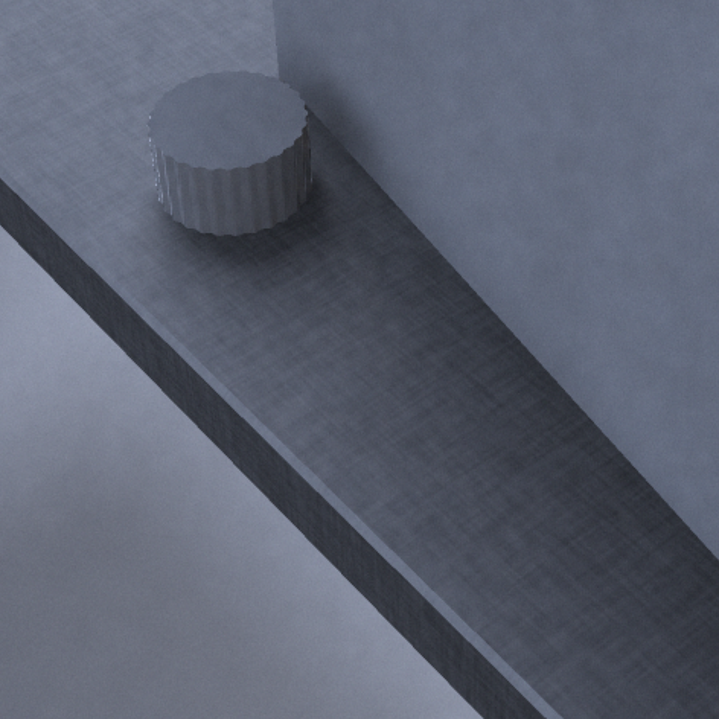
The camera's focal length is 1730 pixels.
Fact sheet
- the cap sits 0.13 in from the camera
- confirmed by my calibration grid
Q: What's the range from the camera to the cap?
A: That 0.13 in doesn't fit this picture. I'd estimate 19.6 in.
